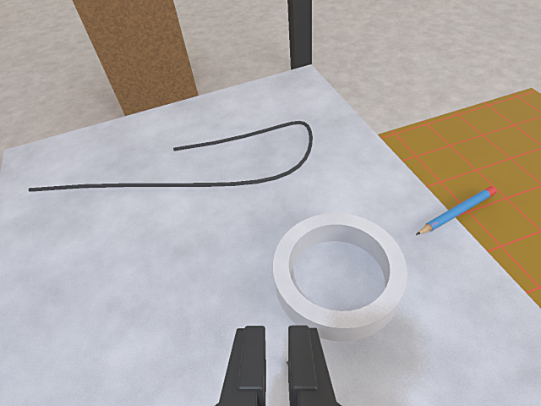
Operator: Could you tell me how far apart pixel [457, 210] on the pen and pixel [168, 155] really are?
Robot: approx. 0.302 m
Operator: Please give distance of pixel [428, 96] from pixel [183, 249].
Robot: approx. 1.669 m
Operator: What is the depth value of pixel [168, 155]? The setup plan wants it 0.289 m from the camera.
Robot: approx. 0.421 m
